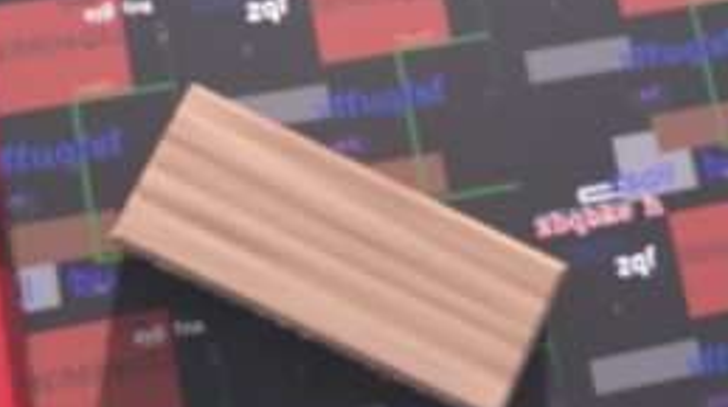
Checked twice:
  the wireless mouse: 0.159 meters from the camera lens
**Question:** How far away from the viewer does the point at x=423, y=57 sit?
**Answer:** About 0.25 meters.

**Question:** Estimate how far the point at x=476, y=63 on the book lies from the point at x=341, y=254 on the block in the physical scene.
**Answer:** About 0.055 meters.

